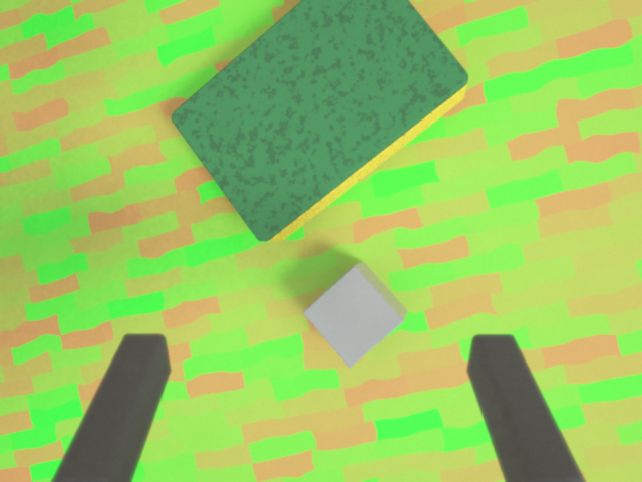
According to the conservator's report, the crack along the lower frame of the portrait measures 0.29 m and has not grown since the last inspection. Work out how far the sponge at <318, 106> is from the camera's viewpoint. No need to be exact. 0.23 m
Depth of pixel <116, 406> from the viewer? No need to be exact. 0.11 m
